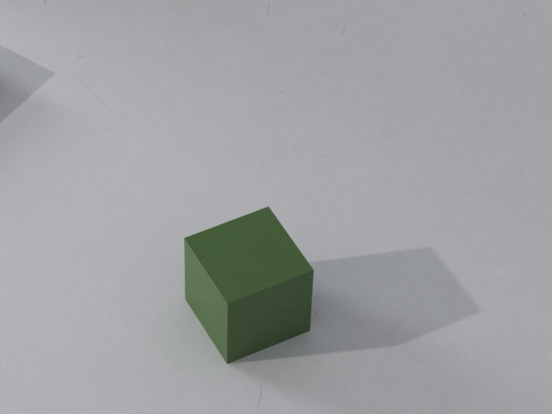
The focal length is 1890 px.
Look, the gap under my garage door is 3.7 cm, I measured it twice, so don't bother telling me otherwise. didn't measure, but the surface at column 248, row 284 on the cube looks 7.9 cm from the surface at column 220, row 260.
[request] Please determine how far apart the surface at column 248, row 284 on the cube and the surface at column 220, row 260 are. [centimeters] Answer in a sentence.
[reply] They're about 1.3 centimeters apart.
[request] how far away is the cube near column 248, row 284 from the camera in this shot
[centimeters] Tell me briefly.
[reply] About 58.3 centimeters.
